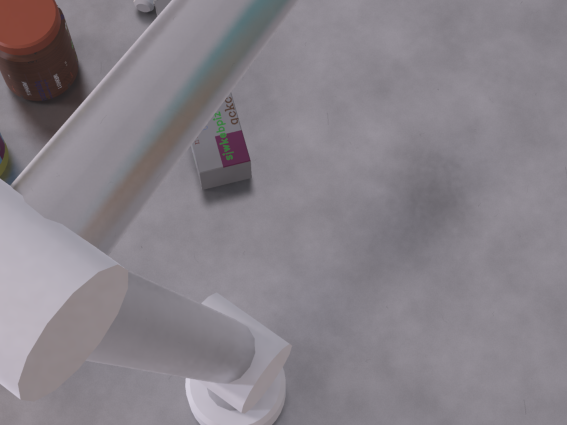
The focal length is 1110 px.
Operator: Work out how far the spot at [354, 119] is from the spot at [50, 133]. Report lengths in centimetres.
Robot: 28.6
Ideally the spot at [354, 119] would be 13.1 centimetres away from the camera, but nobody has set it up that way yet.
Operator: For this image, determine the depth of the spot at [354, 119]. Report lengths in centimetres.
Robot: 104.5
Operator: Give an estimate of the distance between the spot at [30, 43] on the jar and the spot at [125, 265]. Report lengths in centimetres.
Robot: 21.1
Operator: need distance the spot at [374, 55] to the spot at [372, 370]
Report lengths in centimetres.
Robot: 31.2
